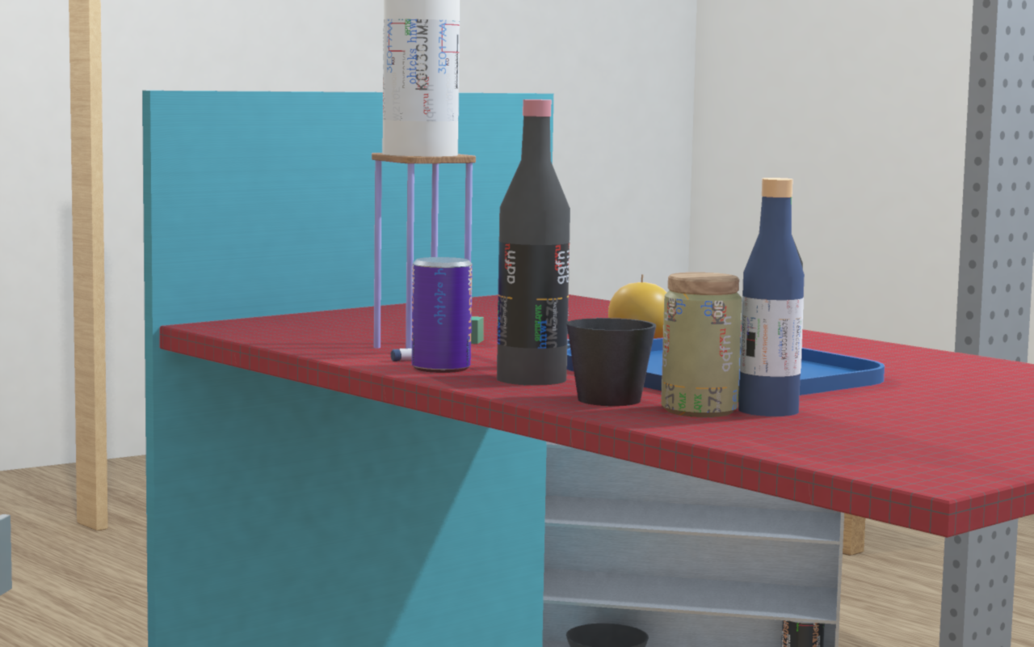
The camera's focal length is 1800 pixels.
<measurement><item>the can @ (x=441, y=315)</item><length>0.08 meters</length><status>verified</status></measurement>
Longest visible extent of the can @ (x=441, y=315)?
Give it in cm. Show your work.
Real span ≈ 8.0 cm (given)
Answer: 8.0 cm
